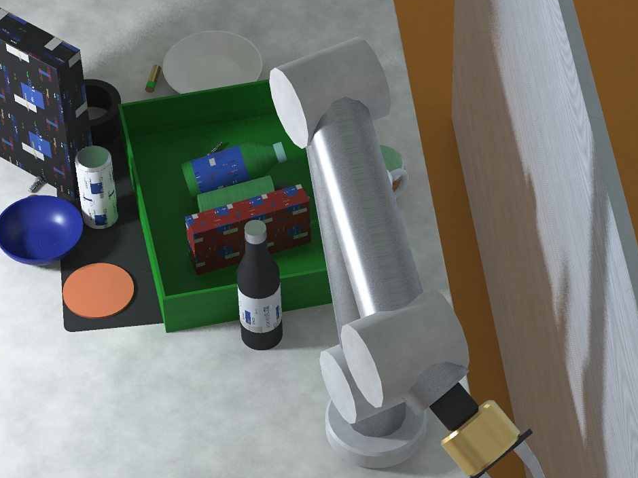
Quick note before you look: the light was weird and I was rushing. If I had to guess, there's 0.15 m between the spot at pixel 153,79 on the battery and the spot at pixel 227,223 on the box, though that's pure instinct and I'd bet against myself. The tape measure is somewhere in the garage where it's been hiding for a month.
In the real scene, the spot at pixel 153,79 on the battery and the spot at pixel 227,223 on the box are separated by 0.41 m, point to point.
